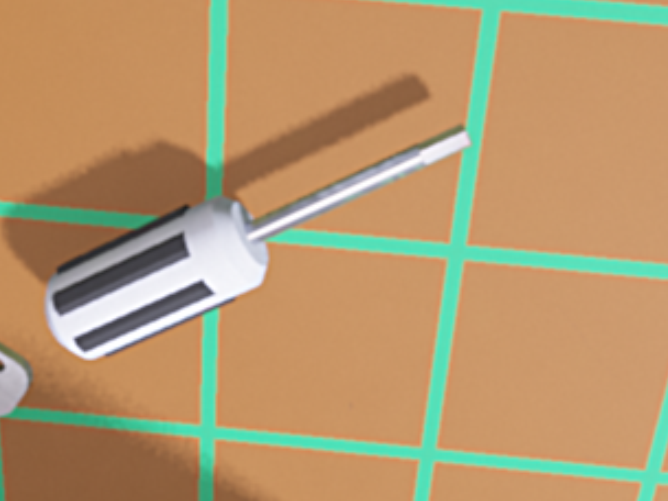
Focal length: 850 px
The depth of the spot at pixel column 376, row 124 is 18 centimetres.
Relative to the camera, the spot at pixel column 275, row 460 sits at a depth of 22 centimetres.
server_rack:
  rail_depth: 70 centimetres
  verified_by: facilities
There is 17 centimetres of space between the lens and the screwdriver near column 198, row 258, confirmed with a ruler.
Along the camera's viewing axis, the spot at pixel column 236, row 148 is 18 centimetres out.
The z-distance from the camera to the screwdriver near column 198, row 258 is 17 centimetres.
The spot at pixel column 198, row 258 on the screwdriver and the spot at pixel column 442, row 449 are 8 centimetres apart.
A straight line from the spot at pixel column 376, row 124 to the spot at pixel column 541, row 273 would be 5 centimetres long.
